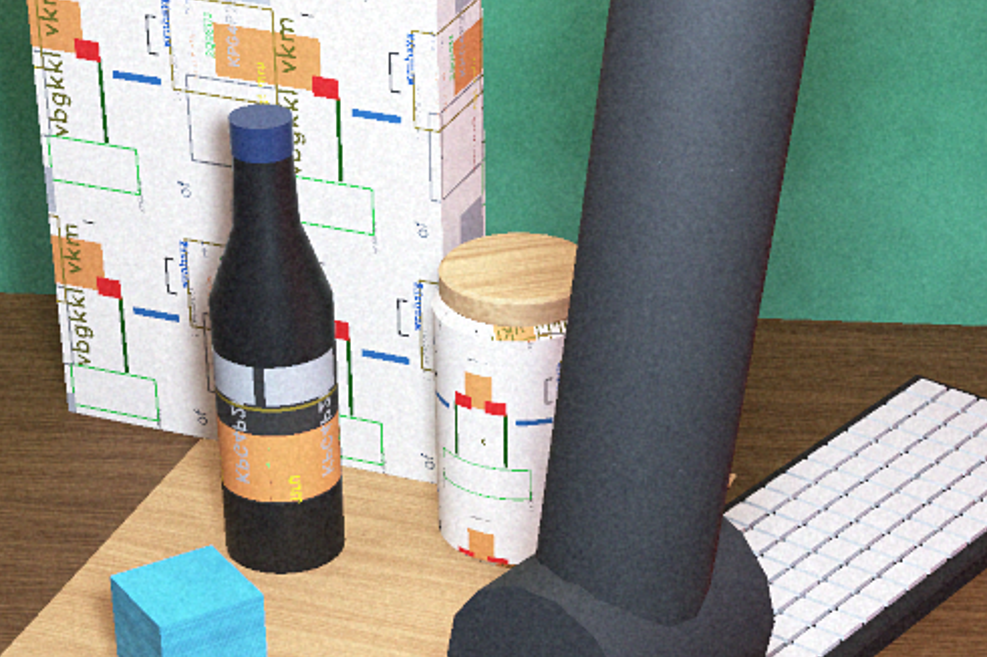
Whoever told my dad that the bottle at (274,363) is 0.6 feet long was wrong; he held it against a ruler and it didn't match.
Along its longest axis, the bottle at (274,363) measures 0.8 feet.
